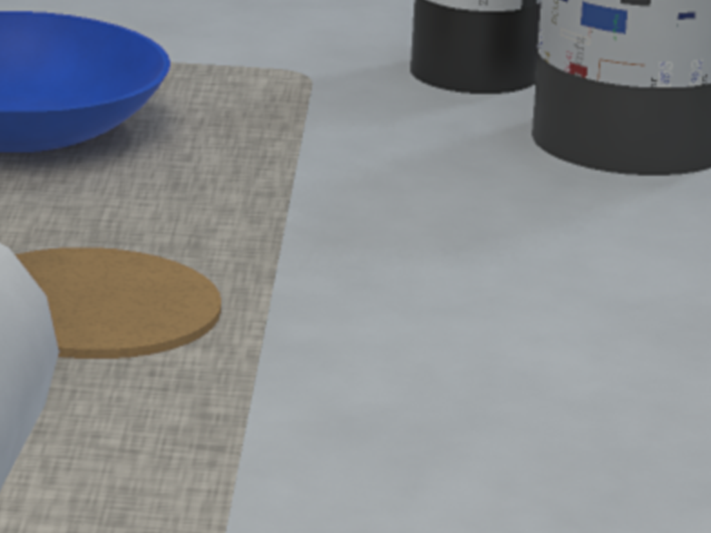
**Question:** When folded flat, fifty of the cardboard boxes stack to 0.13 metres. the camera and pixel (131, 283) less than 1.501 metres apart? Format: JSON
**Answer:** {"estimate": true}

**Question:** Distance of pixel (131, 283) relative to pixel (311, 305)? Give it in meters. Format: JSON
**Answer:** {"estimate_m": 0.07}

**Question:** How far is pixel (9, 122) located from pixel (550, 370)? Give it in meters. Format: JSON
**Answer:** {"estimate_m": 0.275}

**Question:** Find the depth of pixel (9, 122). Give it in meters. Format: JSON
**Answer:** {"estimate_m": 1.374}

